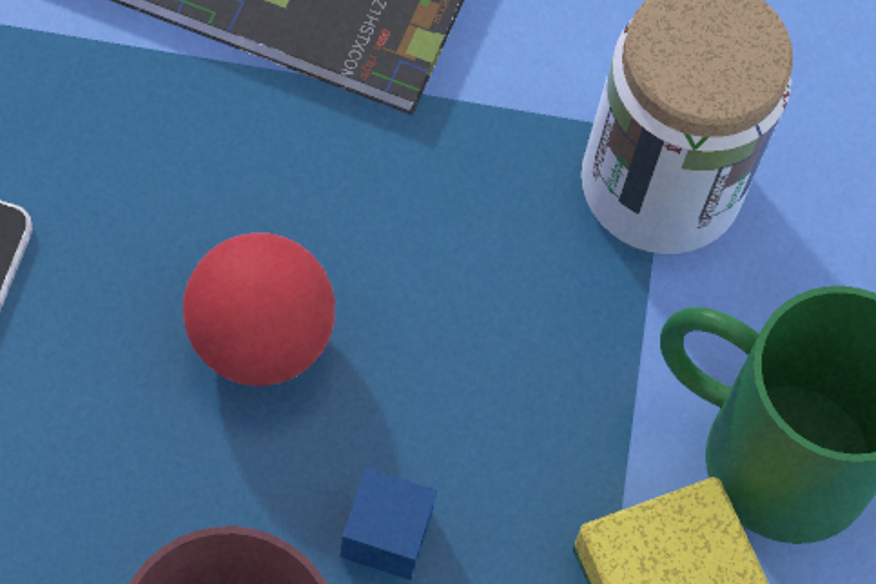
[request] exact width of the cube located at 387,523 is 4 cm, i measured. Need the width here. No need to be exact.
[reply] 4 cm.
